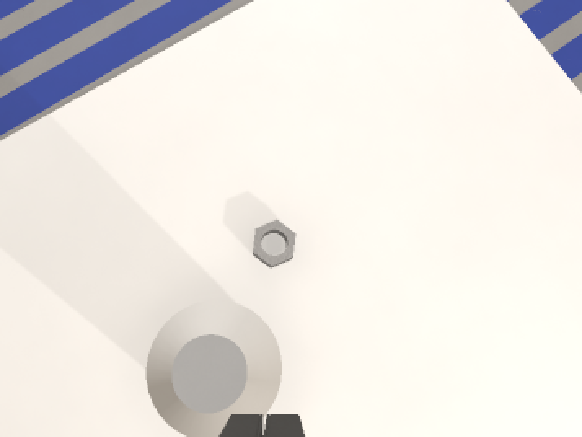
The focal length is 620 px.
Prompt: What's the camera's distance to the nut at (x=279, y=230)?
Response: Roughly 39.1 centimeters.

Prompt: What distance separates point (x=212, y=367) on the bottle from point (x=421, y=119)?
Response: Around 24.9 centimeters.

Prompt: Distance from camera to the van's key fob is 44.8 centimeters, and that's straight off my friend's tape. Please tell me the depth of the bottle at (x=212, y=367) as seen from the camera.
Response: Around 25.1 centimeters.

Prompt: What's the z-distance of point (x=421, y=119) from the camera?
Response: Roughly 42.7 centimeters.

